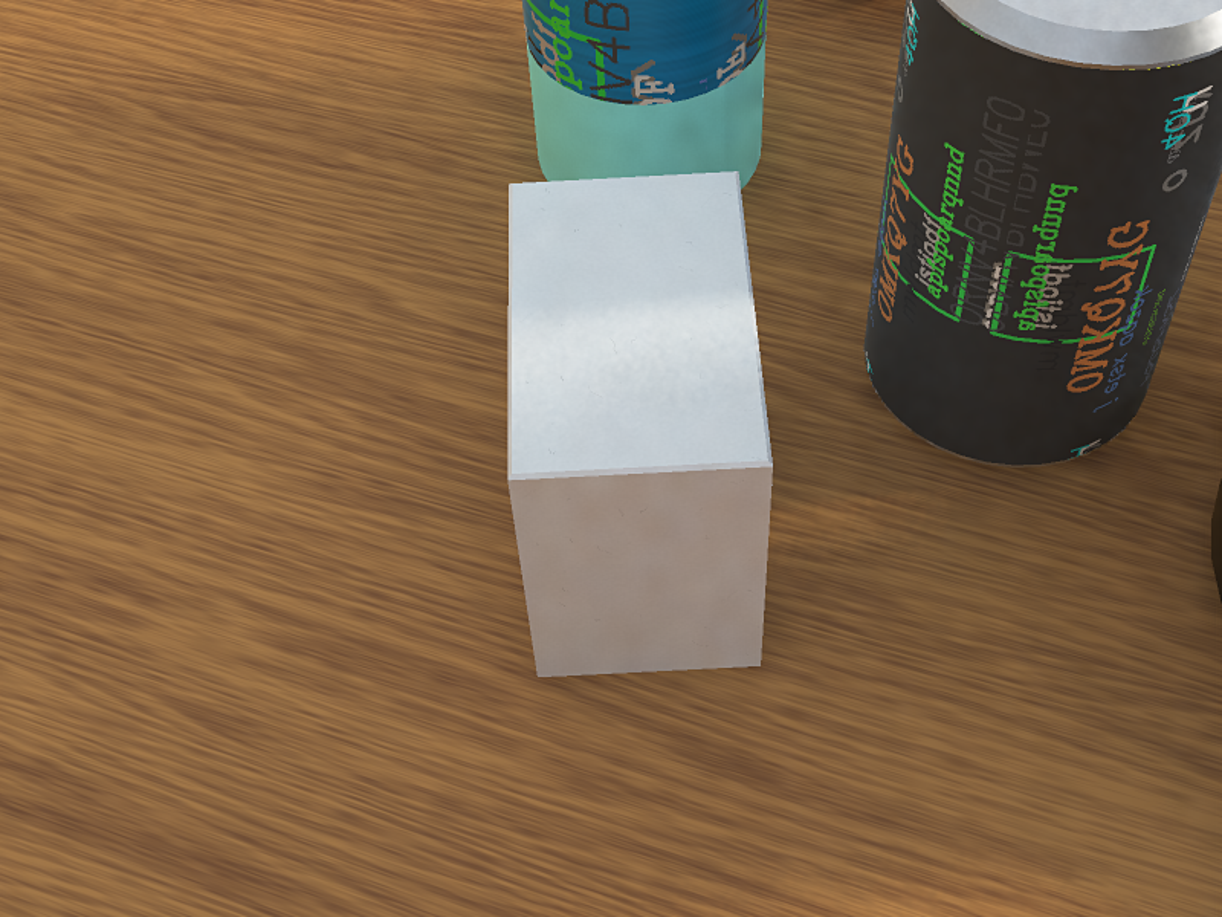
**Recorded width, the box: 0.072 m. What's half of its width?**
0.036 m

